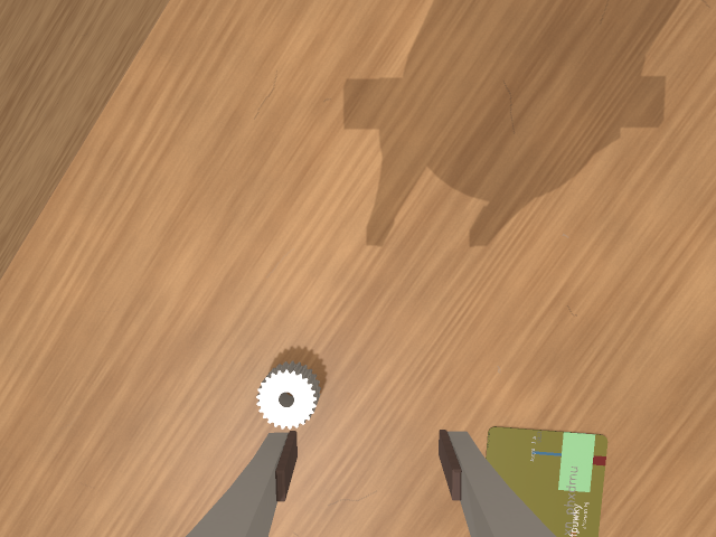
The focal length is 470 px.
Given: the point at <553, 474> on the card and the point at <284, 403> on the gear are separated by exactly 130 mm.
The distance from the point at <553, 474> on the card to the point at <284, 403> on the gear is 130 mm.
